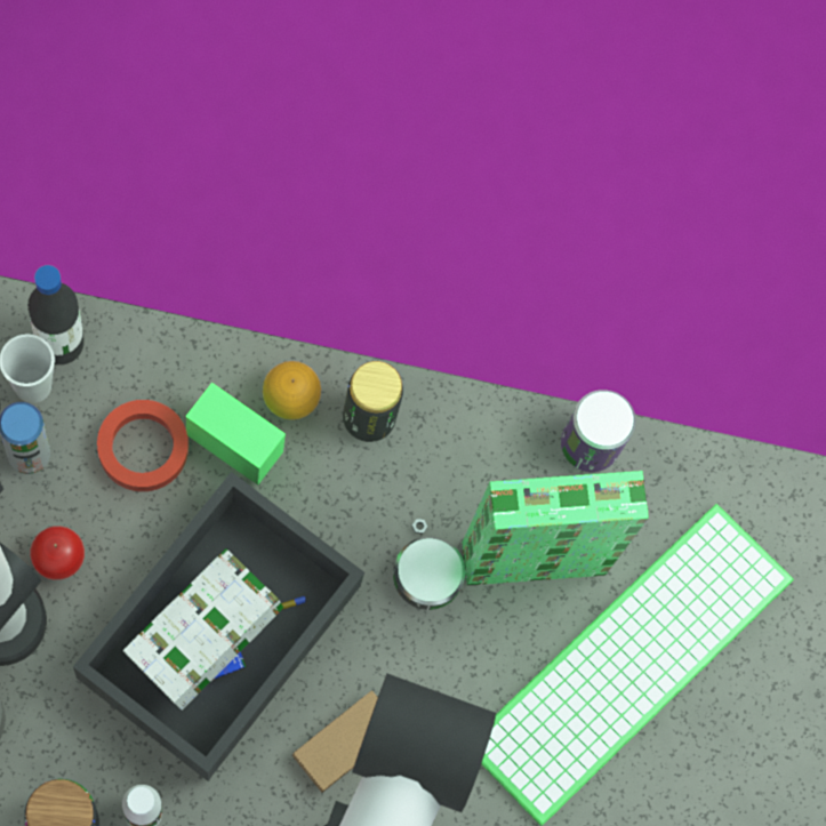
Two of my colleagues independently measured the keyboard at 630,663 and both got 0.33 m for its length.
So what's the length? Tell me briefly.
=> It's 0.33 m long.
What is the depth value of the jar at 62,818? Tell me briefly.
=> 1.94 m.
